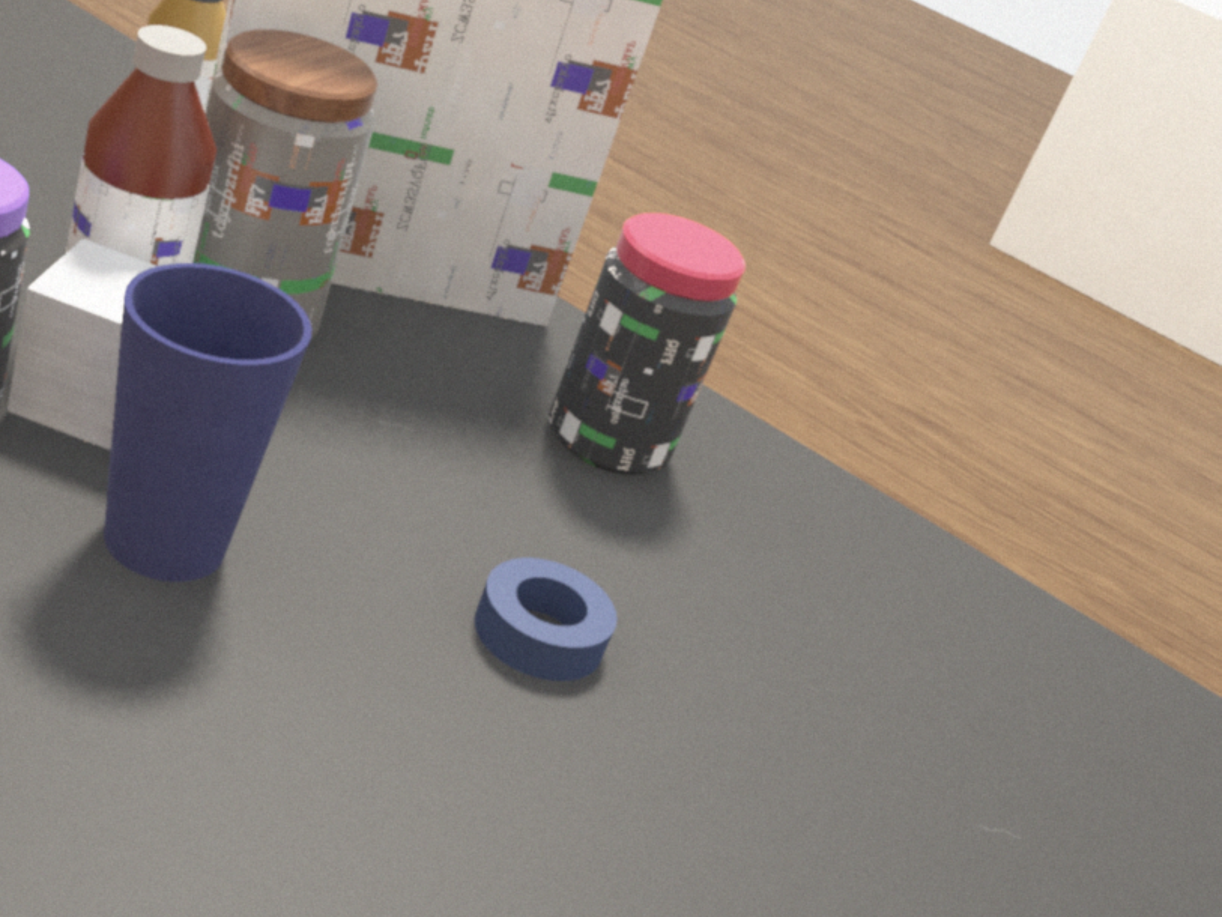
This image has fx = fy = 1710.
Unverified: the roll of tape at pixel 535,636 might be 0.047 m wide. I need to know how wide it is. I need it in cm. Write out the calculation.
Depth ~ 71.3 cm
Endpoints: (483, 593), (606, 645)
Apparent size = sqrt((606 - 483)**2 + (645 - 593)**2) = 134 px
True size = depth * apparent size / focal length = 71.3 * 134 / 1710 = 5.6 cm
